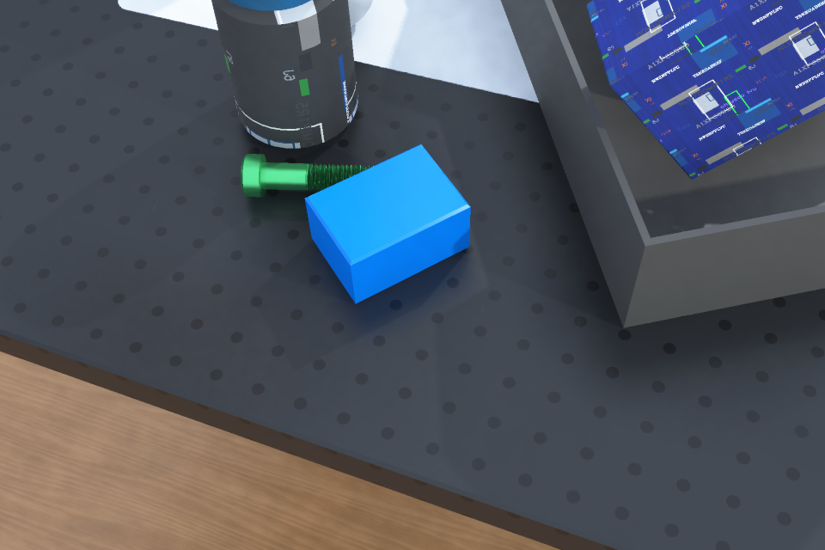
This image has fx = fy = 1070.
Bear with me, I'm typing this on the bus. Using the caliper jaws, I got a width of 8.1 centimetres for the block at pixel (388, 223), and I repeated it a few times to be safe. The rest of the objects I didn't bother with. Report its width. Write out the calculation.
True span = 8.1 cm, as given
Answer: 8.1 cm
